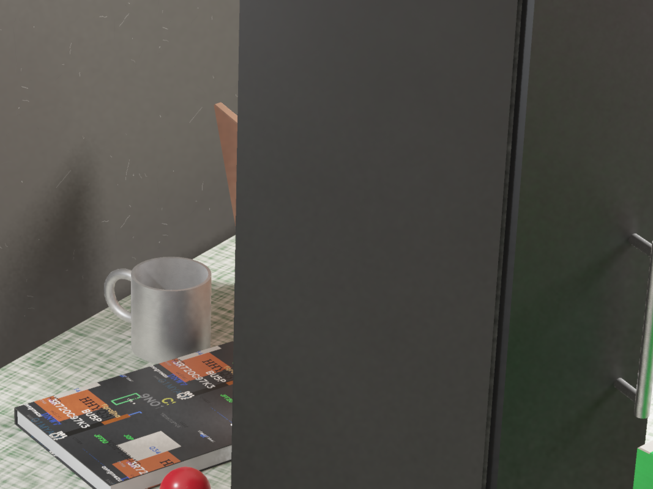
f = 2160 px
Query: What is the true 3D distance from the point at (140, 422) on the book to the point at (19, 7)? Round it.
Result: 0.4 m
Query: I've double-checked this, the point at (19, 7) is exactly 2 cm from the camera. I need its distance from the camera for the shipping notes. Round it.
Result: It looks closer to 2 m, so I'd double-check that 2 cm.
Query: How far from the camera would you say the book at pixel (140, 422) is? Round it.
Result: 1.9 m
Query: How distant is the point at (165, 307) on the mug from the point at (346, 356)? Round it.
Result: 0.5 m
